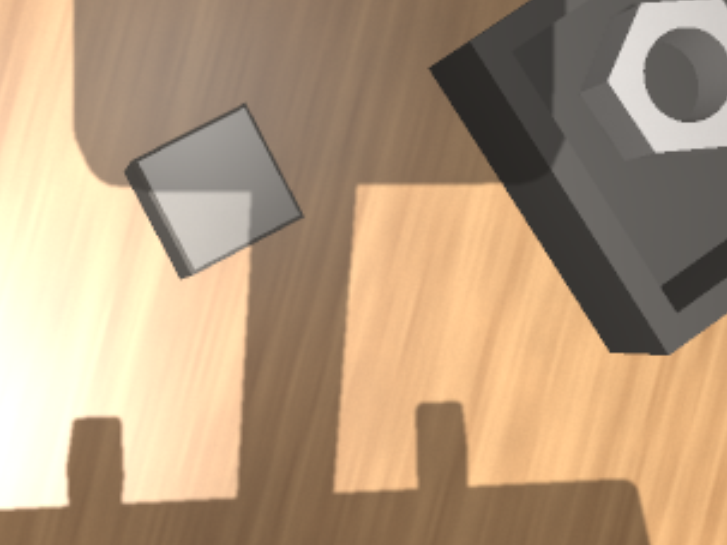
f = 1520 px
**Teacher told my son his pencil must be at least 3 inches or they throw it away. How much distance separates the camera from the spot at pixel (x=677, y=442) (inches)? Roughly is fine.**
17 inches

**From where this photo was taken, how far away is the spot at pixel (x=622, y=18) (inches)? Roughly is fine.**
16 inches

